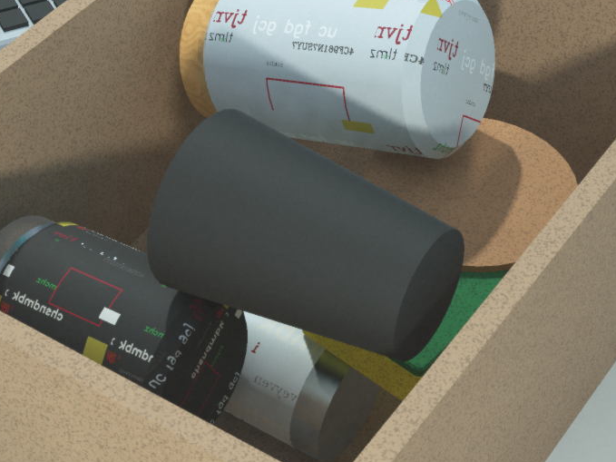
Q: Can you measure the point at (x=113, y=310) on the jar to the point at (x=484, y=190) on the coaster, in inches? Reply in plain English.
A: 7.4 inches
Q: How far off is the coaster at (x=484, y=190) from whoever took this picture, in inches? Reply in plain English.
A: Around 29.9 inches.
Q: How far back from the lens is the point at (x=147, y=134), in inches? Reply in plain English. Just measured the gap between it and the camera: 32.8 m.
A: 32.8 m can't be right. It looks like about 32.8 inches.
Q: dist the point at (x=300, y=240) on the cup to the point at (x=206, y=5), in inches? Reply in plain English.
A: I'd say 7.8 inches.
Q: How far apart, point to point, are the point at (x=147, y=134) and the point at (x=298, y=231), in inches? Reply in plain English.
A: Estimated: 9.1 inches.
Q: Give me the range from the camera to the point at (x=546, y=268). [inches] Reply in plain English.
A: Roughly 24.6 inches.
